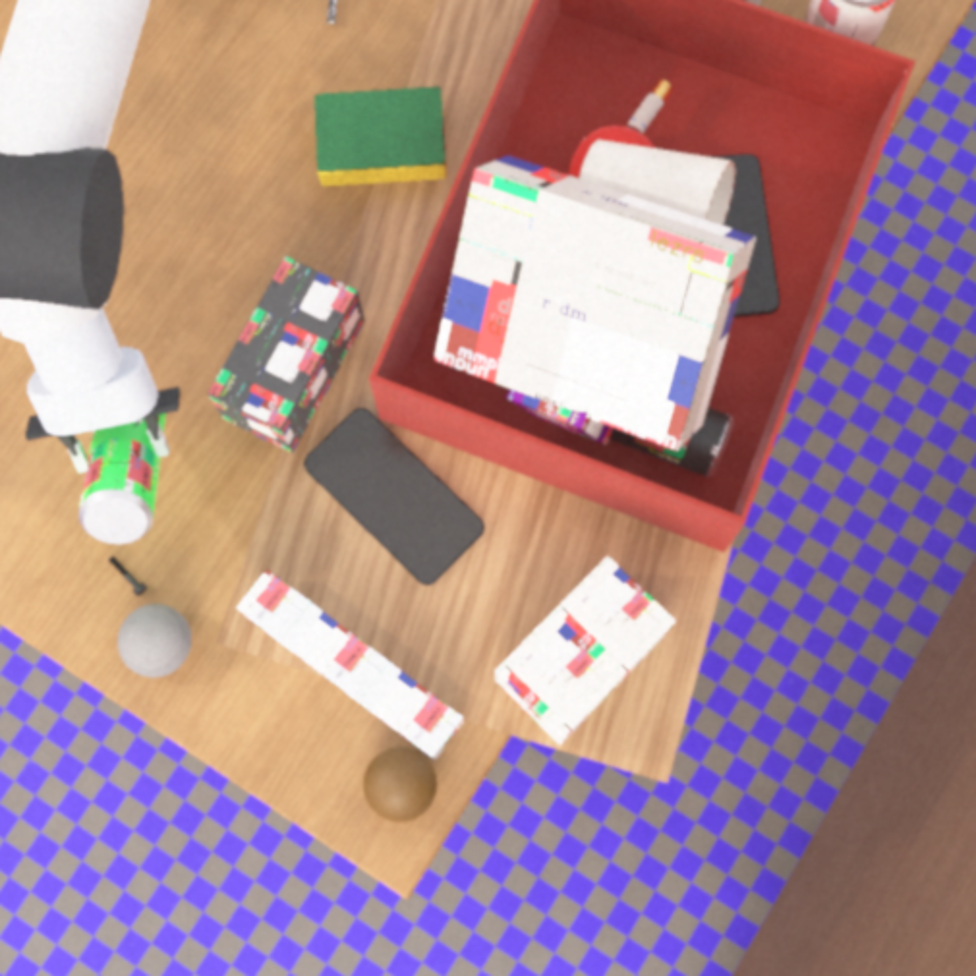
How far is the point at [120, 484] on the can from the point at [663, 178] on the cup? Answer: 1.5 feet
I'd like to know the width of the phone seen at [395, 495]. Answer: 0.2 feet
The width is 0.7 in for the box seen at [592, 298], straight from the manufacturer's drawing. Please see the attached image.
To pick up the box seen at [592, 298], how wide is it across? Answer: 0.7 in can't be right. It looks like about 0.7 feet.
